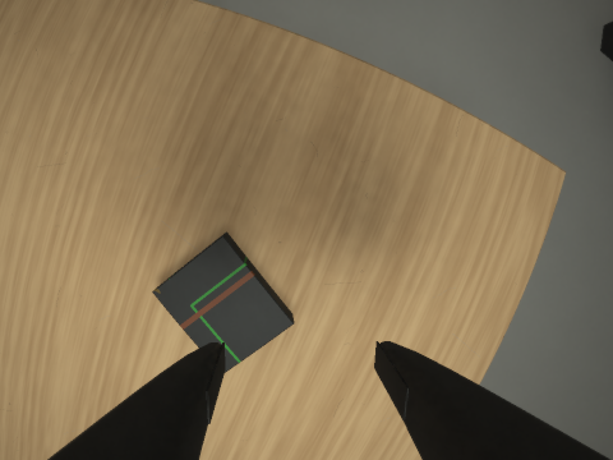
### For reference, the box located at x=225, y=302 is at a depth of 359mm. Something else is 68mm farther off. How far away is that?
427mm

